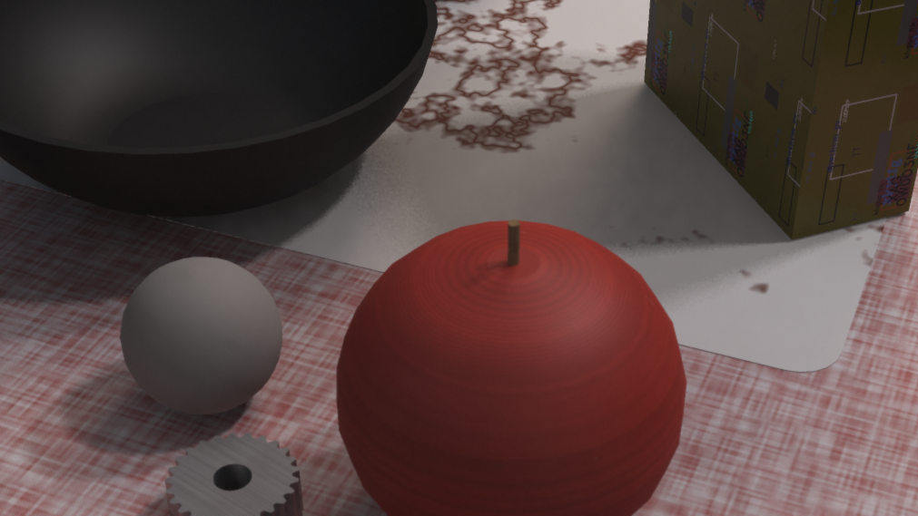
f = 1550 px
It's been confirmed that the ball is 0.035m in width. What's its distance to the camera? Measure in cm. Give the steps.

Actual size ~ 3.5 cm (given)
Edge pixels: (120, 335), (281, 335)
Size in pixels = 281 - 120 = 161 px
Distance from the camera = focal length * actual size / size in pixels = 1550 * 3.5 / 161 = 33.7 cm
